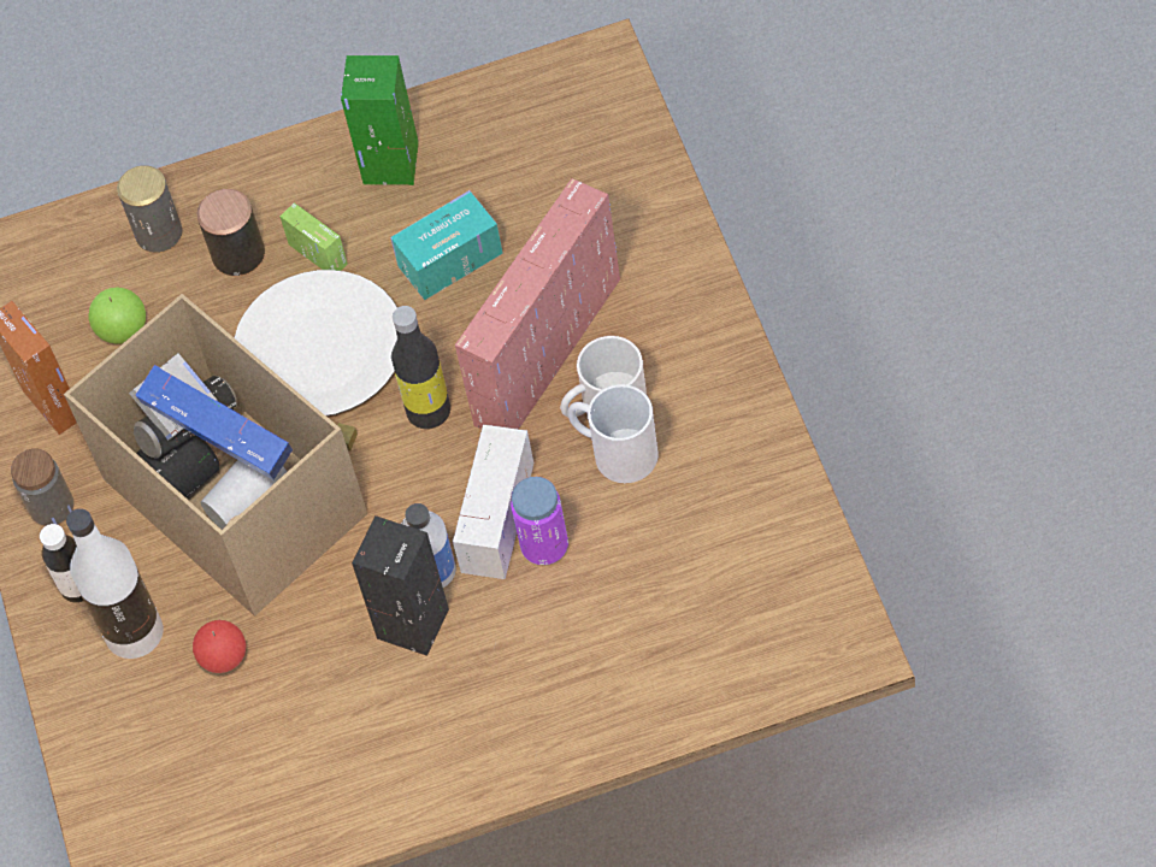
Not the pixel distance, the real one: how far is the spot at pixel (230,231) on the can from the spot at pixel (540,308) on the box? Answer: approx 1.5ft
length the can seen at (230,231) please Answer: 0.4ft end to end.
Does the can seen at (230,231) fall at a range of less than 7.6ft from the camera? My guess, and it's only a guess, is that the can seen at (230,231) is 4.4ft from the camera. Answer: No
